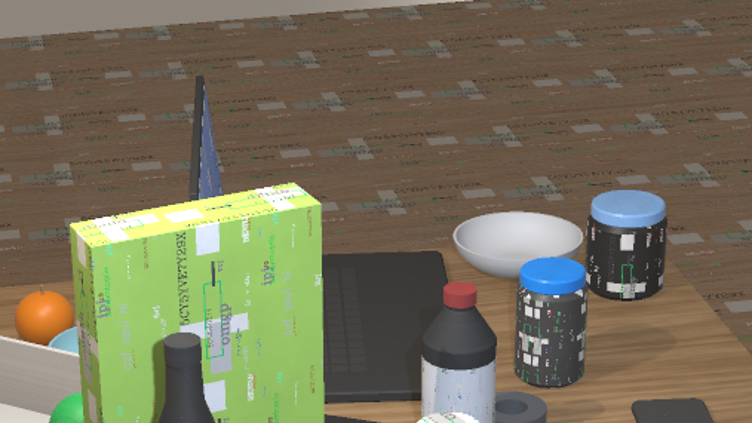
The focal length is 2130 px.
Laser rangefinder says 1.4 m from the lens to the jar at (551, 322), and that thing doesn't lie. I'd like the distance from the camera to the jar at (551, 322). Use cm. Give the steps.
Depth ≈ 140.0 cm, as given
There's nothing to calculate: the depth is 140.0 cm.
